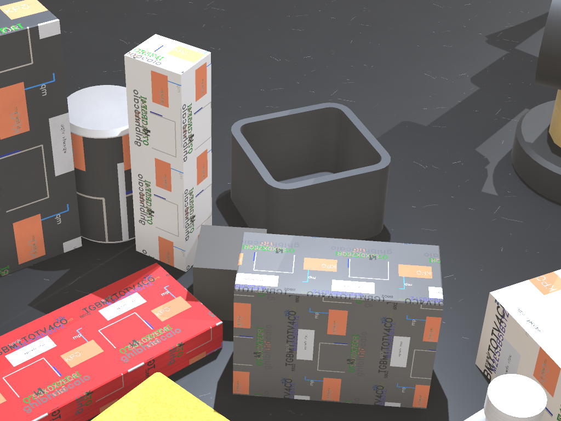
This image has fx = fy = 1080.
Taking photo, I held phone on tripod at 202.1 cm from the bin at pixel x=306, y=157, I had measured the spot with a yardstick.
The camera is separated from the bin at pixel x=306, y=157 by 202.1 cm.
